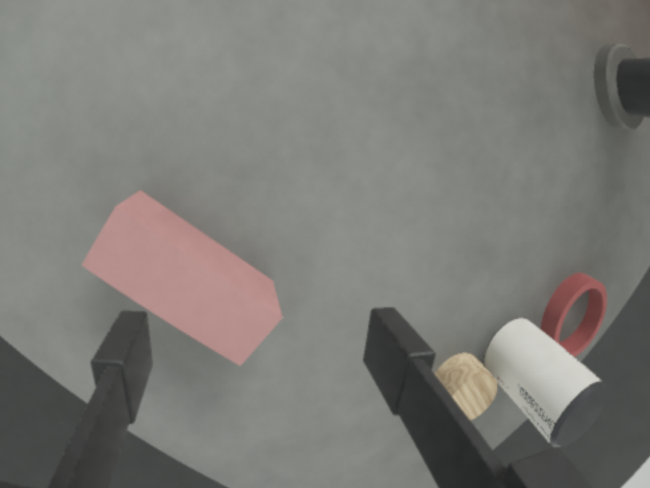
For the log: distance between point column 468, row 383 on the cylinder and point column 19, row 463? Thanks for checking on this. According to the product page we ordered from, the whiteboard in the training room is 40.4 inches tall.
70 inches

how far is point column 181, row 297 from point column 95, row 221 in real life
3.9 inches

